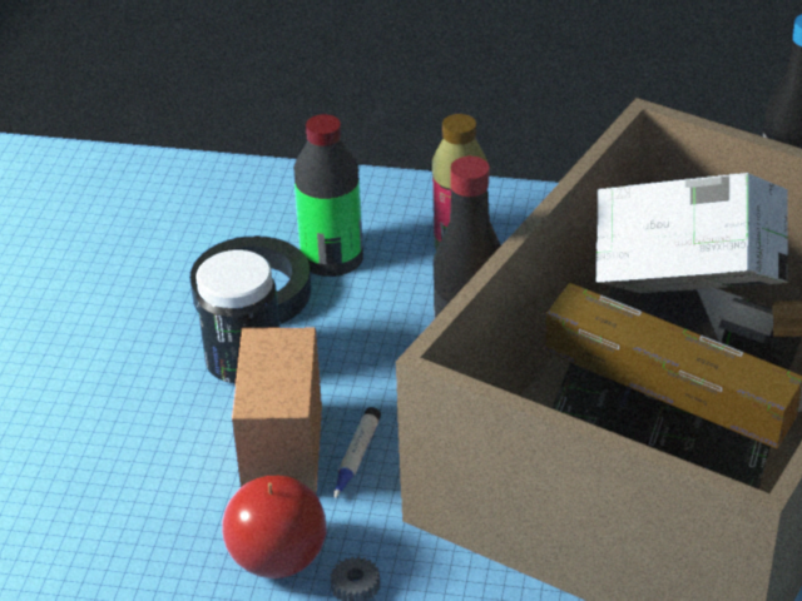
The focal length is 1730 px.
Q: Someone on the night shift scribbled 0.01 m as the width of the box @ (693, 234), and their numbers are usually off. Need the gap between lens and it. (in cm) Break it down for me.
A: Real span ≈ 8.8 cm
Edges: (688, 179), (696, 288)
Span in the image = √((696 − 688)² + (288 − 179)²) = 109 px
Distance from the camera = focal length × real span / span in the image = 1730 × 8.8 / 109 = 139.7 cm
